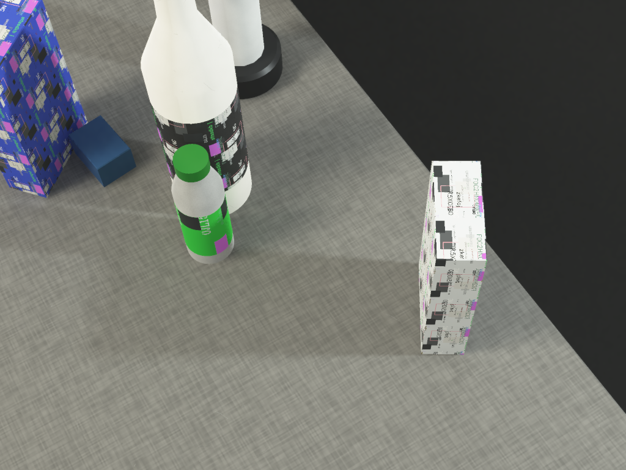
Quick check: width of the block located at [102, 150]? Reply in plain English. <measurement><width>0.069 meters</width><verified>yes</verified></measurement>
Measured across, the block located at [102, 150] comes to 0.069 meters.
